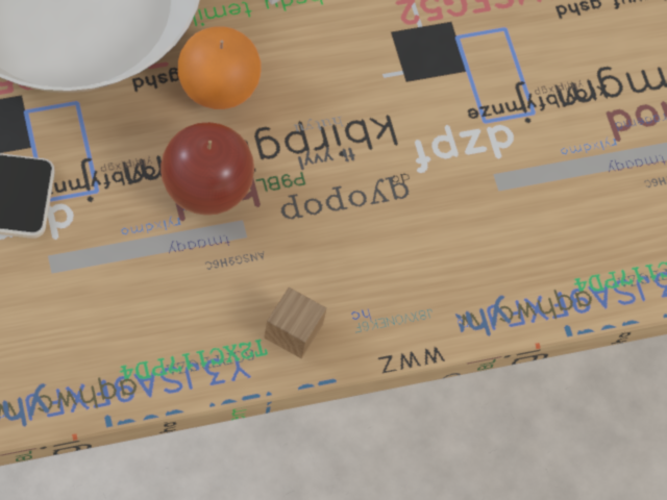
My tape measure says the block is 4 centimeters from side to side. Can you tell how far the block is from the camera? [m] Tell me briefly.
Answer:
Depth: 1.61 m.
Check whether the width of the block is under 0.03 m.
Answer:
no
